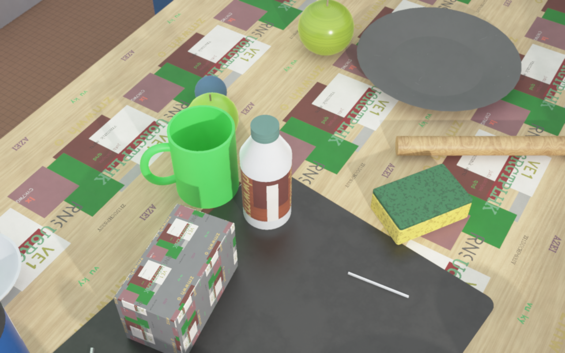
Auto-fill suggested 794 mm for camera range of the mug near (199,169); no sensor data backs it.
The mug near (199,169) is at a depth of 775 mm.
